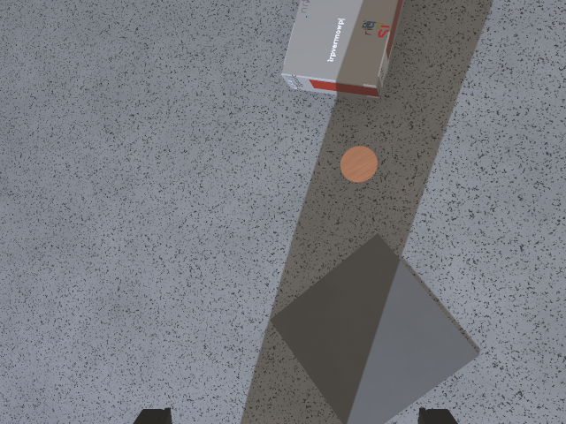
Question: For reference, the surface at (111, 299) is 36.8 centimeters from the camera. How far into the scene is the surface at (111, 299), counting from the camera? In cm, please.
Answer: 36.8

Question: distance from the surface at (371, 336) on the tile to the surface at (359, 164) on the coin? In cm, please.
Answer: 11.6

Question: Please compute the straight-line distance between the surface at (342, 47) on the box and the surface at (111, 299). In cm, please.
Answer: 26

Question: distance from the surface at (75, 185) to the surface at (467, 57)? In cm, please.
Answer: 32.2

